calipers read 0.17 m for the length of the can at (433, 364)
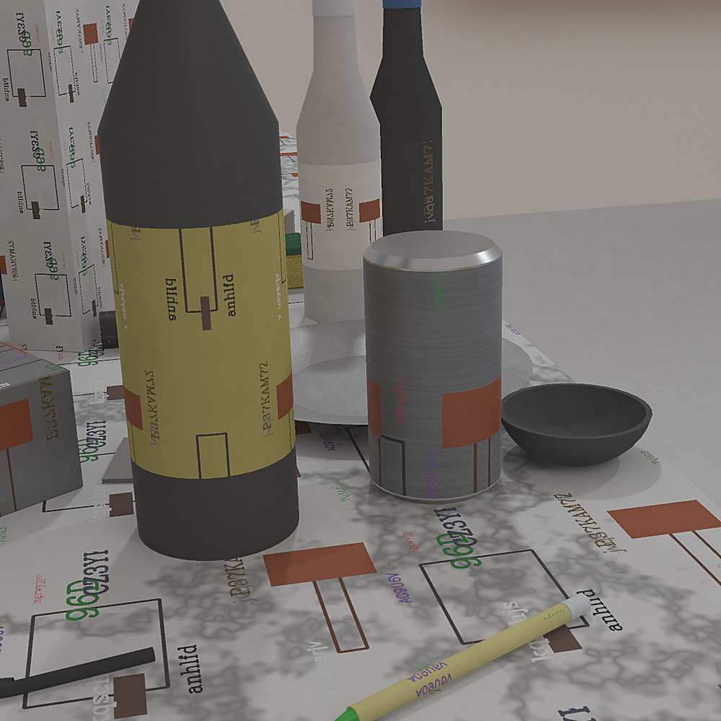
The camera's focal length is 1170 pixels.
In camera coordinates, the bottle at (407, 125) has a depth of 1.156 m.
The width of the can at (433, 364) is 0.082 m.
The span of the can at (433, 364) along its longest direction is 0.17 m.
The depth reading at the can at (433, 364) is 0.691 m.
